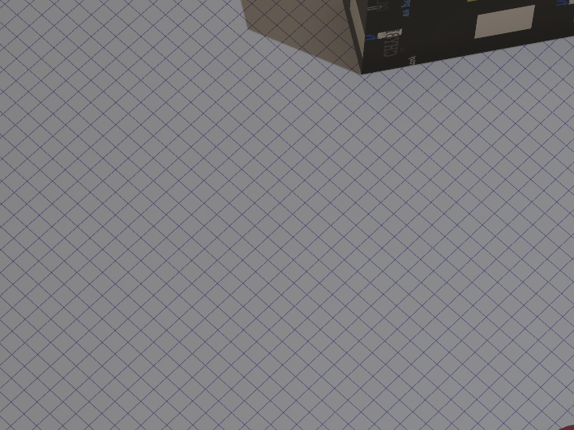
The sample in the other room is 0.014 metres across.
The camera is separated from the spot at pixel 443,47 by 2.3 metres.
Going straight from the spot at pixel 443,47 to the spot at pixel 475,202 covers 0.1 metres.
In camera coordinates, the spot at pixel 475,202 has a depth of 2.3 metres.
